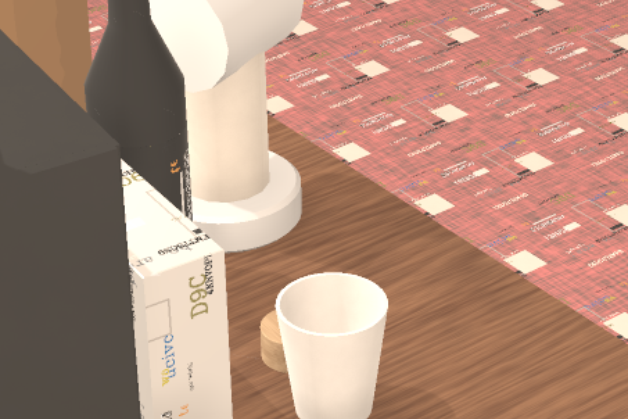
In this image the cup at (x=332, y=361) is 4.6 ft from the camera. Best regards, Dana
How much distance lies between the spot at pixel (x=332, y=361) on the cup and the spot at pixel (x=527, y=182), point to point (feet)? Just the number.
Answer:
5.3
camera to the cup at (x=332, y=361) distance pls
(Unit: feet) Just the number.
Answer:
4.6
